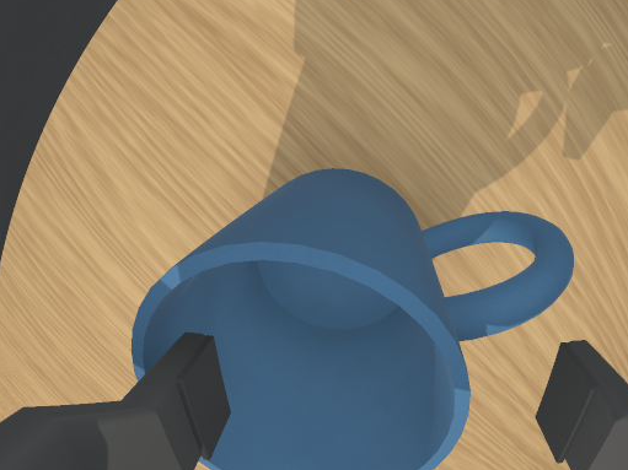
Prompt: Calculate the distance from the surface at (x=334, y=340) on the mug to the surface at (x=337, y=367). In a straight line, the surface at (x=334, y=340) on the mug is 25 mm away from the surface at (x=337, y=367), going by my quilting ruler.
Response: 25 mm

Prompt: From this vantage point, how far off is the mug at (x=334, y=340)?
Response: 198 mm

